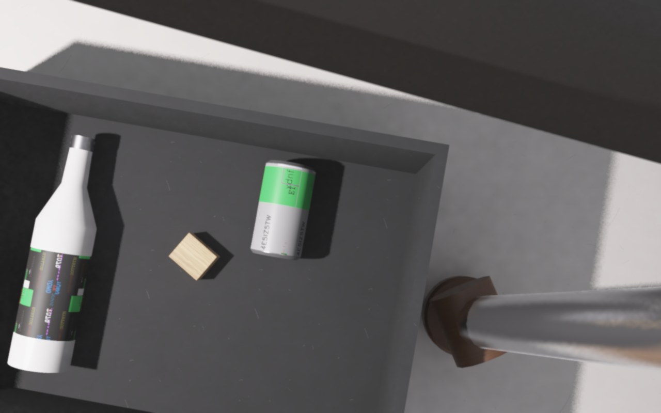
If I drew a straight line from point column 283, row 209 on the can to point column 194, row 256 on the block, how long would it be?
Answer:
Approx. 138 mm.
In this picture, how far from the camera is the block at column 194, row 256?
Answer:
Approx. 1036 mm.
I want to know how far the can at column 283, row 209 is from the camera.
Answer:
Approx. 1000 mm.
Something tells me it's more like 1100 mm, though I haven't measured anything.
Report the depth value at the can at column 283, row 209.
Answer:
Approx. 1000 mm.
